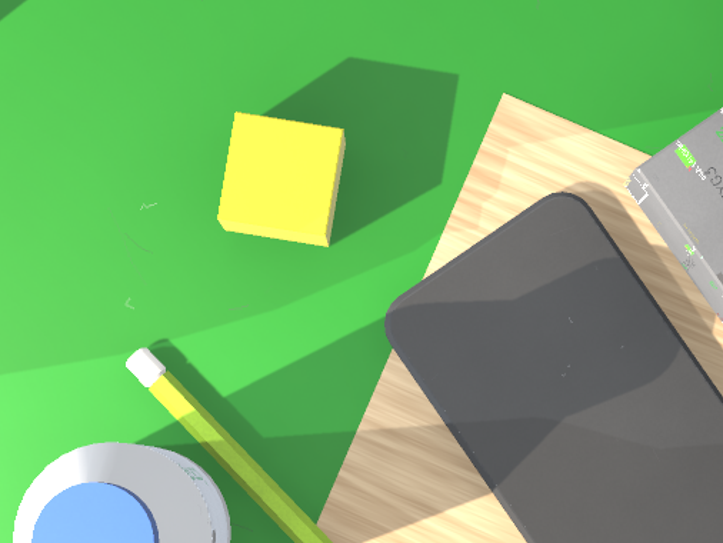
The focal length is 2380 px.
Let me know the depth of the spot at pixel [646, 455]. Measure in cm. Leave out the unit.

69.6

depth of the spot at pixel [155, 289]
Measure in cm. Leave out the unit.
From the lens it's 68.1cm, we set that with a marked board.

68.1

